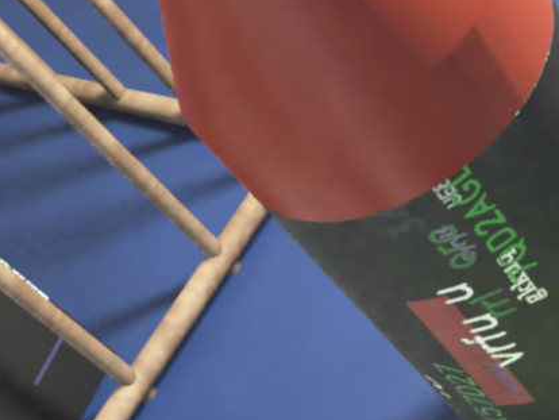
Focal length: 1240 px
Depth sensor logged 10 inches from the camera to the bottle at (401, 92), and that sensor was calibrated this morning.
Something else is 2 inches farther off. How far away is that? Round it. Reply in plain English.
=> That would be 12 inches.
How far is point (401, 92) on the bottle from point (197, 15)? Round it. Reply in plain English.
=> Straight line: 2 inches.
